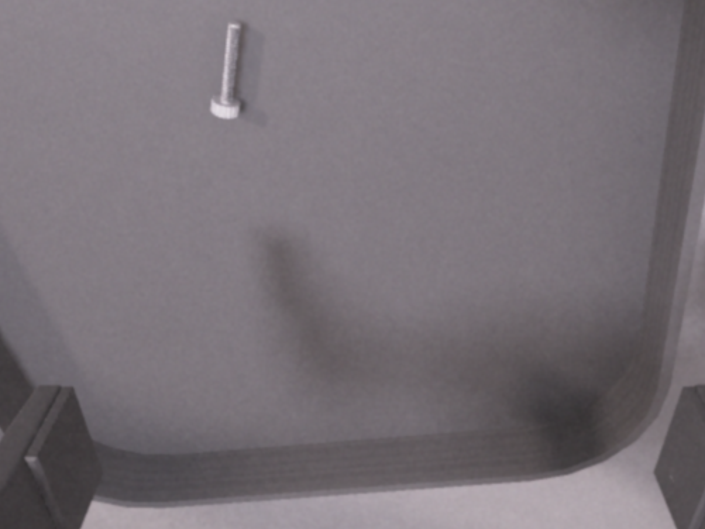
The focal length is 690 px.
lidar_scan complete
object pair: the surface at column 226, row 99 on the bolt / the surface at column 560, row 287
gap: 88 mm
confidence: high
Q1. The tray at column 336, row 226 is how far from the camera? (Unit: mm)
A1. 157 mm.

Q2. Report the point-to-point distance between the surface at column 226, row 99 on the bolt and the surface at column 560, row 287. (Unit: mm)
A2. 88 mm.

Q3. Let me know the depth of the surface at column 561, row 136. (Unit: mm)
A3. 142 mm.

